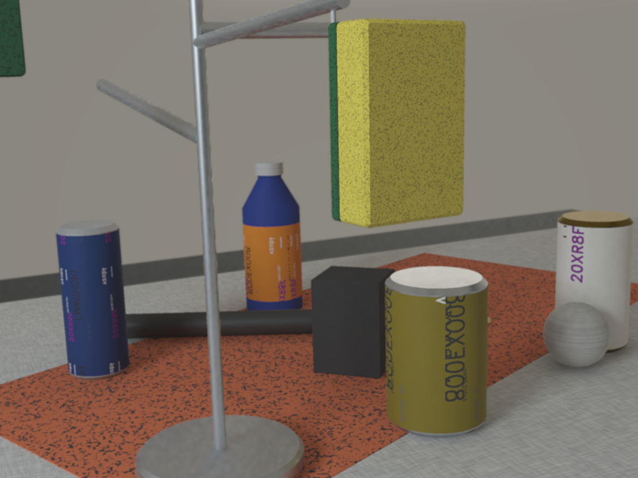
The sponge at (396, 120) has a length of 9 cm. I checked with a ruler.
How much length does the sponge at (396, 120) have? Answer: 9 cm
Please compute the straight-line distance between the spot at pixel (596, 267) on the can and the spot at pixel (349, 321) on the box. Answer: 22 cm
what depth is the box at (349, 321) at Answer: 69 cm
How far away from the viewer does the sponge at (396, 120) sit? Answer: 37 cm
